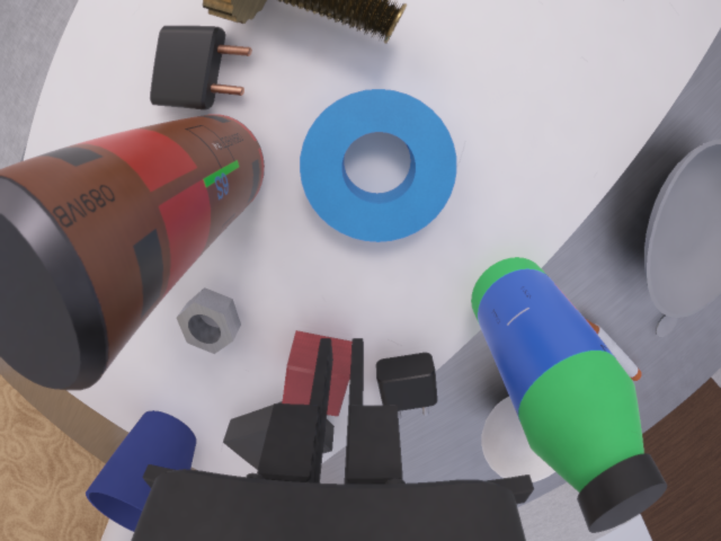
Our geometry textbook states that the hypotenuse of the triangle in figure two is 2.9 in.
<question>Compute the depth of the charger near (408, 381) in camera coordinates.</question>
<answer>8 in</answer>
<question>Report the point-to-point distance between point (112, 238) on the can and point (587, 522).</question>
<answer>5.9 in</answer>
